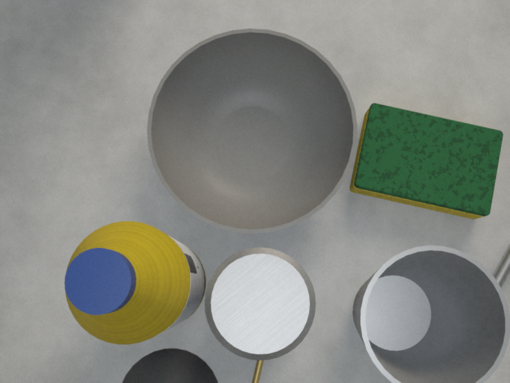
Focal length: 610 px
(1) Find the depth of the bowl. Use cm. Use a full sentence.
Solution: The z-distance from the camera to the bowl is 49.6 centimeters.
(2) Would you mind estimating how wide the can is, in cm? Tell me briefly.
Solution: In reality, the can is 6.5 centimeters wide.
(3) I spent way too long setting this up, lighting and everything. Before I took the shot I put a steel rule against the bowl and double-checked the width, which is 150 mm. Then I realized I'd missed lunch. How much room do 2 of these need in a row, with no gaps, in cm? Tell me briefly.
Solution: That comes to 30 centimeters.
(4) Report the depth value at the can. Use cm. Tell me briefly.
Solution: The depth at the can is 35.2 centimeters.
